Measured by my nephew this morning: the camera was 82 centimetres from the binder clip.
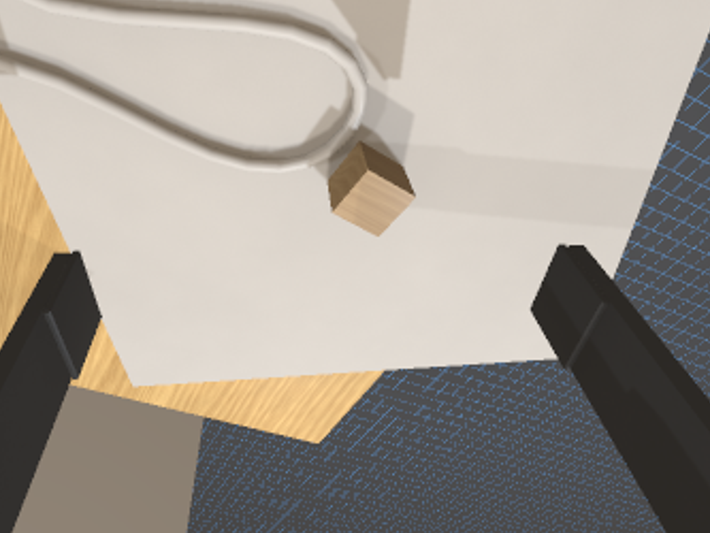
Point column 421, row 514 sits 242 centimetres from the camera.
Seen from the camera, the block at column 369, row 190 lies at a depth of 15 centimetres.
